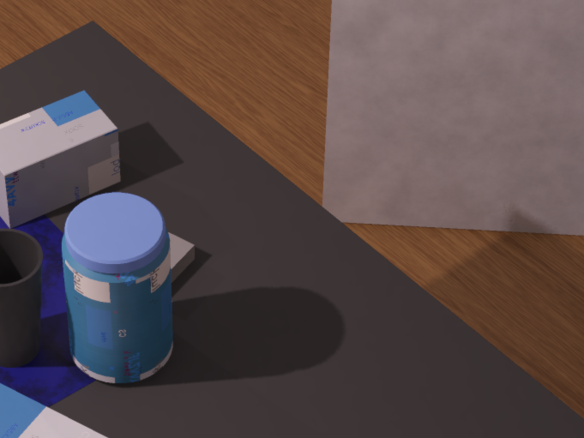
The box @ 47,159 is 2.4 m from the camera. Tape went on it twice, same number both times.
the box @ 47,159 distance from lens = 2.4 m
